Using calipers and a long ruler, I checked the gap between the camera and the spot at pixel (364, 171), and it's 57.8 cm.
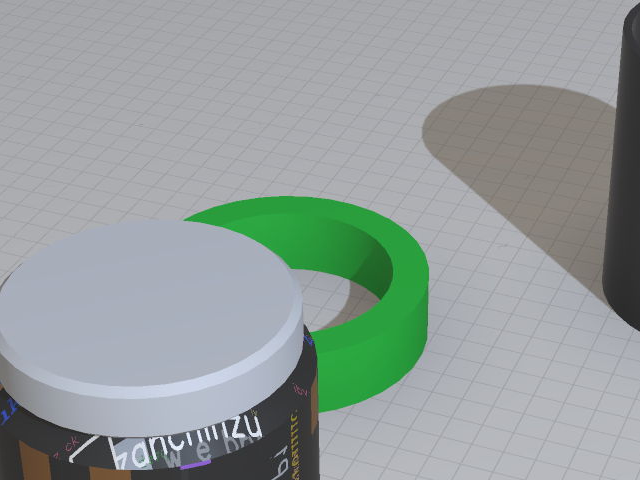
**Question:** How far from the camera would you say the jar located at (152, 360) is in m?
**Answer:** The z-distance from the camera to the jar located at (152, 360) is 0.333 metres.

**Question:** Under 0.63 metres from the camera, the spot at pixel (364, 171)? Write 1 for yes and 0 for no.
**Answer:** 1

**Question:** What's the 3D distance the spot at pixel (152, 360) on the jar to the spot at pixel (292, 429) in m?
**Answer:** As the crow flies, the spot at pixel (152, 360) on the jar to the spot at pixel (292, 429) is 0.032 metres.

